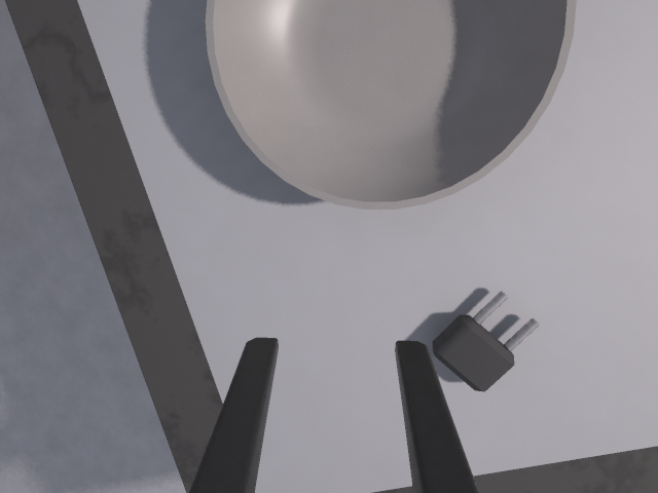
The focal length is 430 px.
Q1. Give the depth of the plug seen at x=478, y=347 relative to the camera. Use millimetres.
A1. about 193 millimetres

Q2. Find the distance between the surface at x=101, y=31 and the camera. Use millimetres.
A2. about 199 millimetres

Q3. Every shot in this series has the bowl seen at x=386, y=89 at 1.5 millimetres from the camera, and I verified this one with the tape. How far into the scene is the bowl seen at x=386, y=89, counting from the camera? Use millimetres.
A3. That 1.5 millimetres doesn't fit this picture. I'd estimate 185 millimetres.

